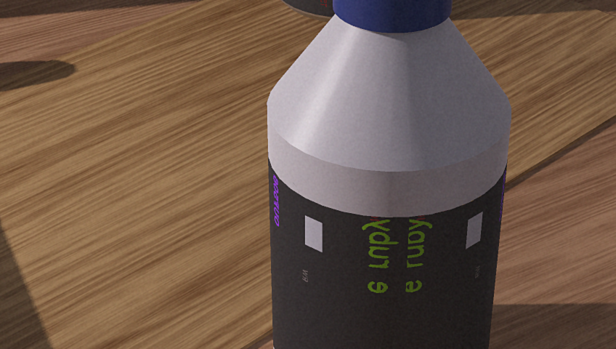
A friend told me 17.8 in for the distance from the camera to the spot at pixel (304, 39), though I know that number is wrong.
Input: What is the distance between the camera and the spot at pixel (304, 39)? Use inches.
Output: 22 in.
